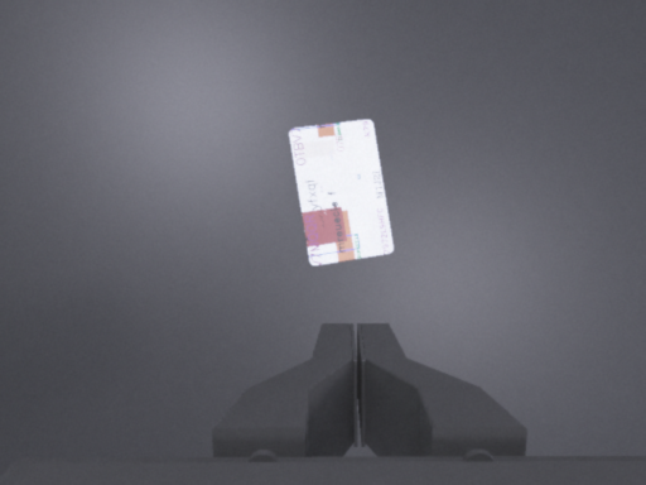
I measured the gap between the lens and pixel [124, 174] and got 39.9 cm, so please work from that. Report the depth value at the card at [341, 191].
42.4 cm.
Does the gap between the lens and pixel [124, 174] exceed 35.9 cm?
Yes.
